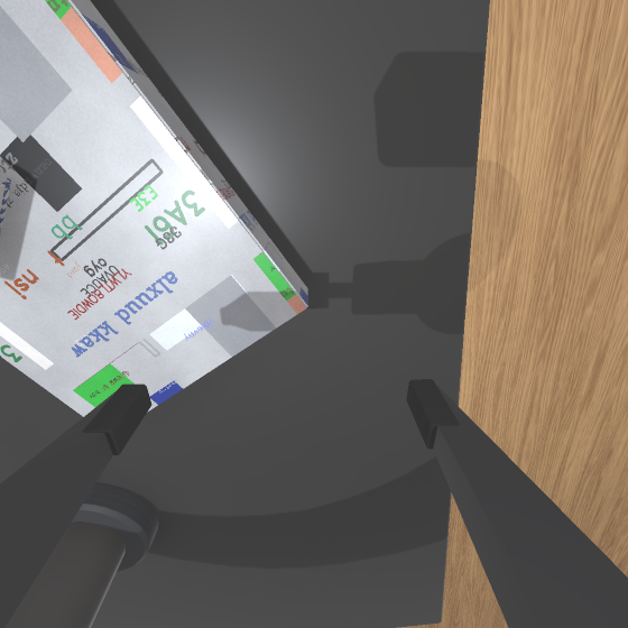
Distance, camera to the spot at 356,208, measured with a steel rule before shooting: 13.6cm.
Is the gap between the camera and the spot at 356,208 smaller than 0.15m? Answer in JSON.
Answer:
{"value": true}
